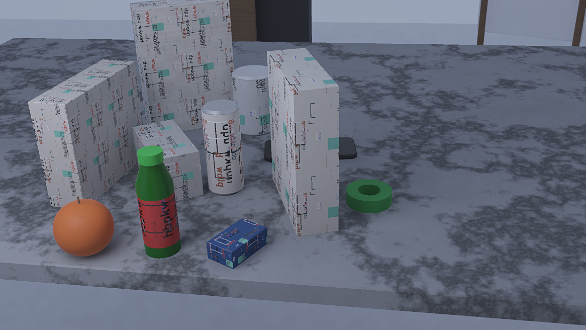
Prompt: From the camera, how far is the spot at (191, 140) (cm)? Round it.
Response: 112

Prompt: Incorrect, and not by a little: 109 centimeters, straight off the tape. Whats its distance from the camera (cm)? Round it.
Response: 109

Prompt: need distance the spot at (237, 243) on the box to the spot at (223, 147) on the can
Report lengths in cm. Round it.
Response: 17

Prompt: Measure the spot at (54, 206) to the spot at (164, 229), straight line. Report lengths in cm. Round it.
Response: 23

